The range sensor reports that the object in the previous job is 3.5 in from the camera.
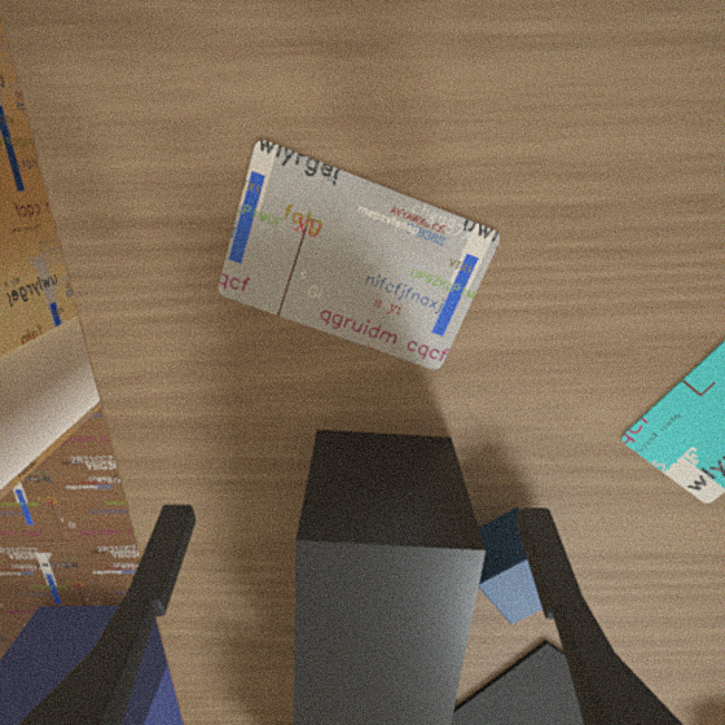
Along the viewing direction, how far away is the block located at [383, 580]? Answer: 5.7 in
